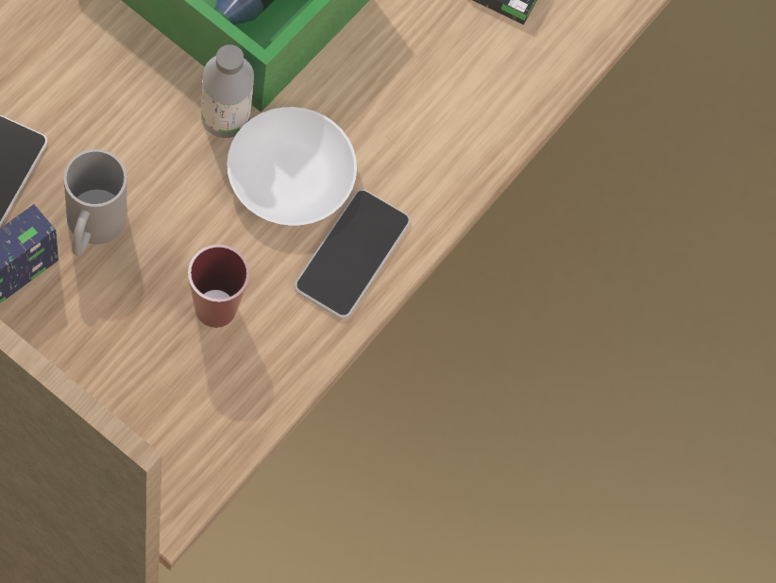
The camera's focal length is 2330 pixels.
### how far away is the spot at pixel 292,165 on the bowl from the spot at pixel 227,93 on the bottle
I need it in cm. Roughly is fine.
14 cm.

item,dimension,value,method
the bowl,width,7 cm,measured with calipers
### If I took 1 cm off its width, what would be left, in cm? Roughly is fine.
6 cm.

